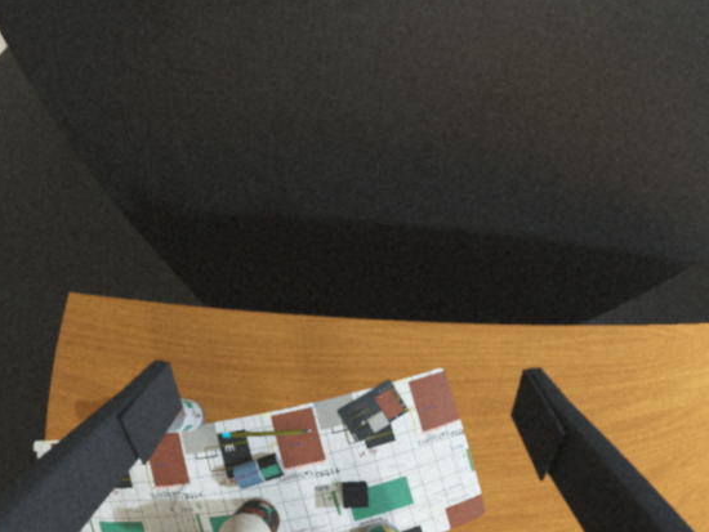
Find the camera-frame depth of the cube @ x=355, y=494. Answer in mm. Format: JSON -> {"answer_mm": 382}
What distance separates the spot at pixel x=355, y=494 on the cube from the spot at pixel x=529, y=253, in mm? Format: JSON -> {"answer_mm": 645}
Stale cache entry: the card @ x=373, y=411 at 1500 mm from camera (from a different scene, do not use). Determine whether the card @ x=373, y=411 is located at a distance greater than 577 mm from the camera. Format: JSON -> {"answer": false}
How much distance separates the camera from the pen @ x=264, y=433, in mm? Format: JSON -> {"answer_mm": 426}
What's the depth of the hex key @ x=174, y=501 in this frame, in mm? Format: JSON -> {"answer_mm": 373}
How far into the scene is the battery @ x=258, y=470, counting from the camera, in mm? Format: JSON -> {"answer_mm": 383}
